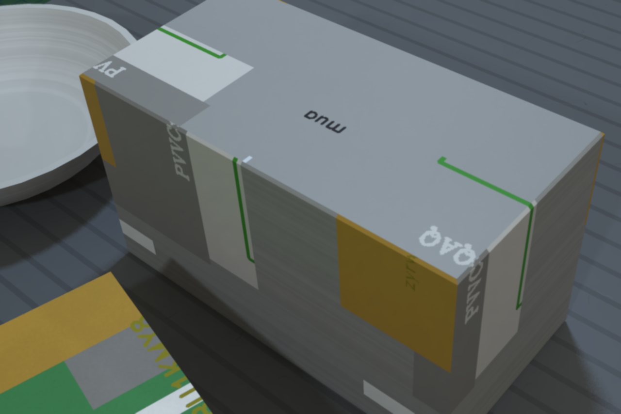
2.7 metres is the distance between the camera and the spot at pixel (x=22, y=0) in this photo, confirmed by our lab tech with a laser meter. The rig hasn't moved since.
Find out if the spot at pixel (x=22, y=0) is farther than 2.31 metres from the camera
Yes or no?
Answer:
yes
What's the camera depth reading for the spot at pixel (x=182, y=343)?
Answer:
approximately 0.36 metres
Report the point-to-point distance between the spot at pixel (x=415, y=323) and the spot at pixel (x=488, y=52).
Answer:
approximately 0.261 metres
